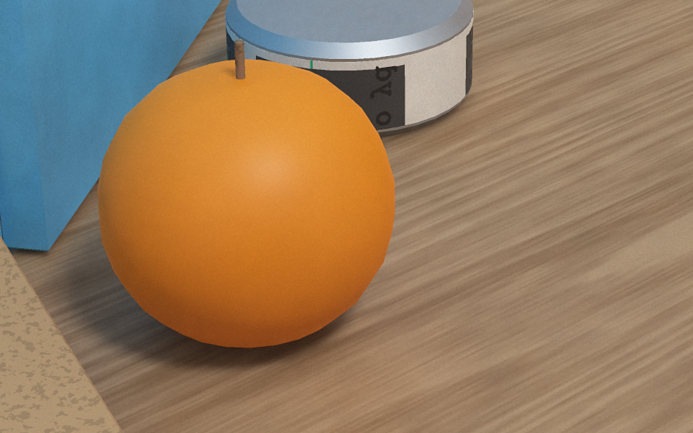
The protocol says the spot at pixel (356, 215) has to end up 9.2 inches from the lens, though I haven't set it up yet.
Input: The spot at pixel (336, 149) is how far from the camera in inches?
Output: Approximately 18.6 inches.
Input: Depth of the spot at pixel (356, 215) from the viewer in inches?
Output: Approximately 18.7 inches.
